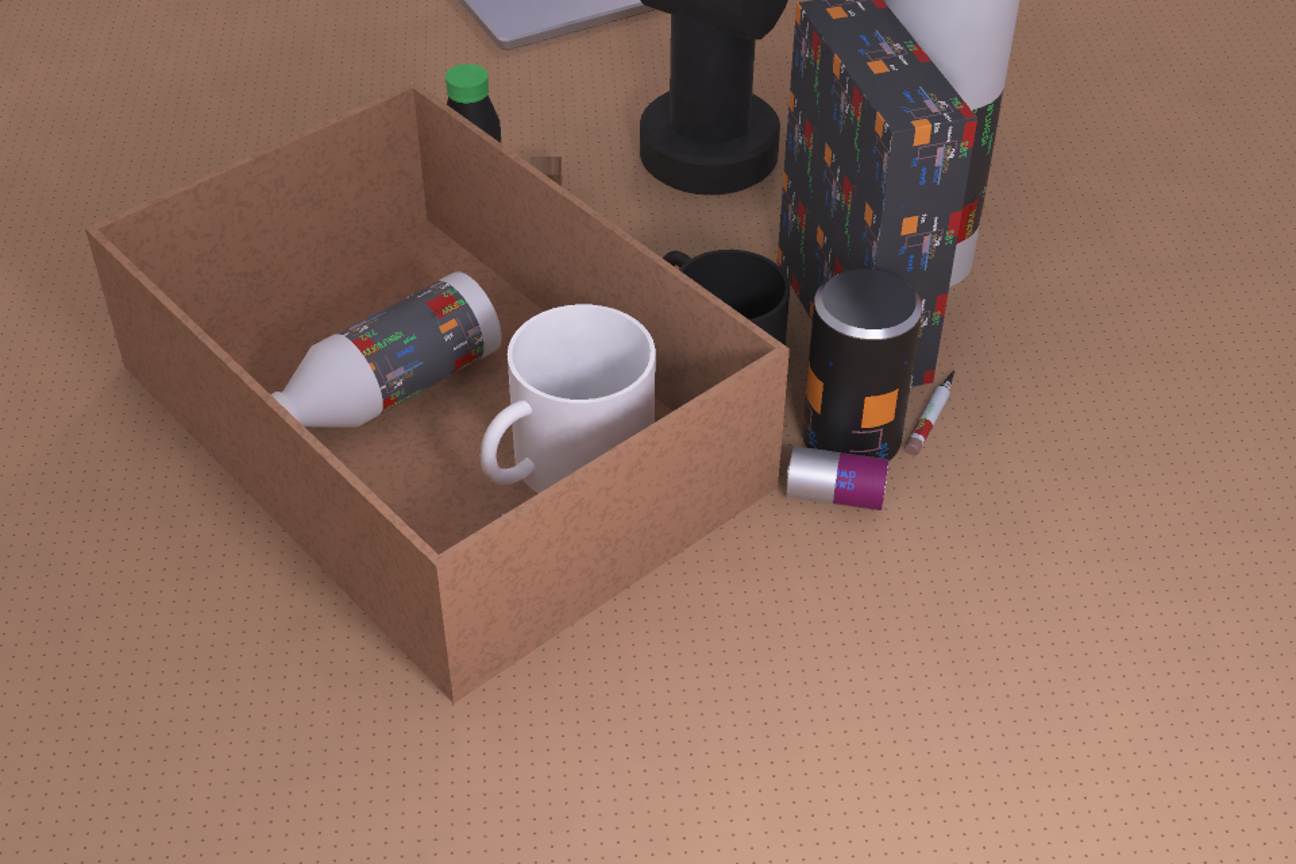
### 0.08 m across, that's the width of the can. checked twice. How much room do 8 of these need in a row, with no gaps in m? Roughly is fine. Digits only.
0.64

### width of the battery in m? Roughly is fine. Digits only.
0.04

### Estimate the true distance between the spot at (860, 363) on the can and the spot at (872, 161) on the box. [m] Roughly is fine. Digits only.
0.16

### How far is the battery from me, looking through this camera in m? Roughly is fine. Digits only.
1.32

